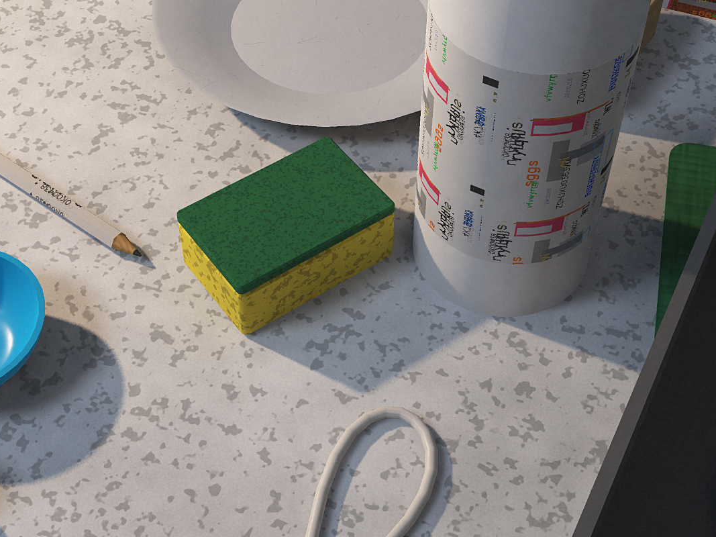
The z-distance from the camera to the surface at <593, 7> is 45.3 centimetres.
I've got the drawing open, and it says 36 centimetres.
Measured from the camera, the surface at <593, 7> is 36 centimetres away.
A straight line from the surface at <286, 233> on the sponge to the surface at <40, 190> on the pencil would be 11.3 centimetres long.
